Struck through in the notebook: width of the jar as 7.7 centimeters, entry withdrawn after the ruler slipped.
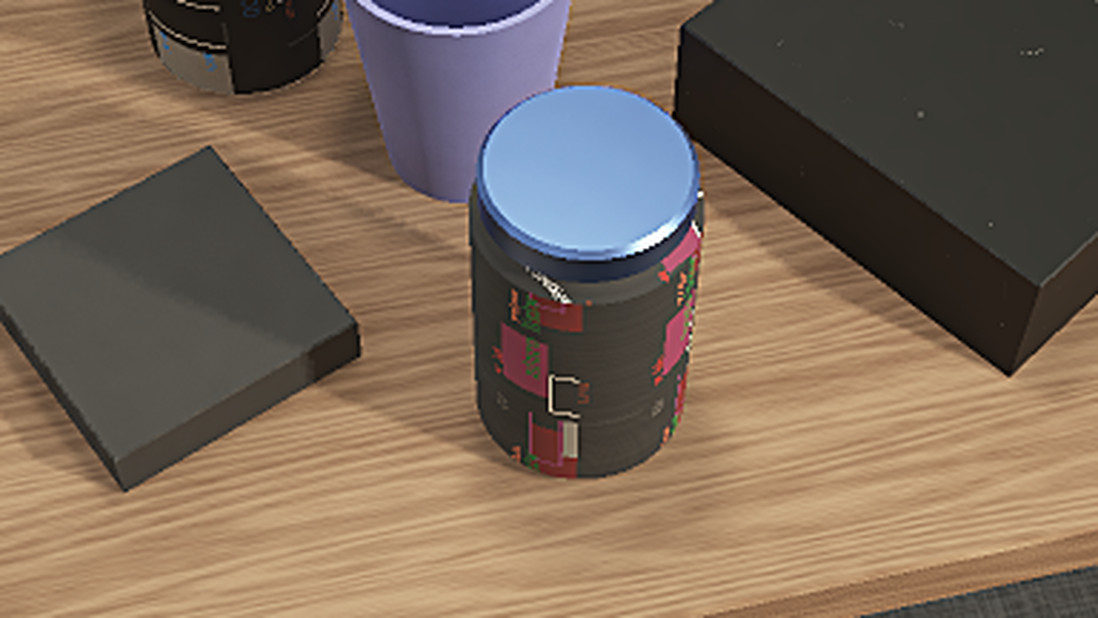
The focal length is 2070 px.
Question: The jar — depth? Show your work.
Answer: Real span ≈ 6.7 cm
Edges: (473, 283), (696, 283)
Apparent span = 696 − 473 = 223 px
Depth = focal length × real span ÷ apparent span = 2070 × 6.7 ÷ 223 = 62.2 cm
